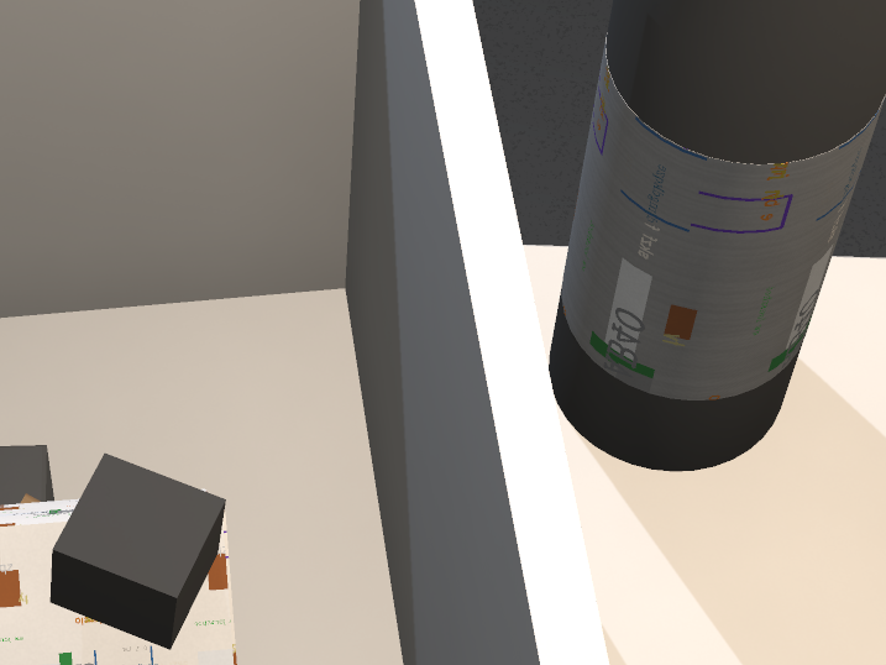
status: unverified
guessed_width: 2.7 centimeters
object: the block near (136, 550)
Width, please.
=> Roughly 3.5 centimeters.
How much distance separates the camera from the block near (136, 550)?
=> 53.4 centimeters.
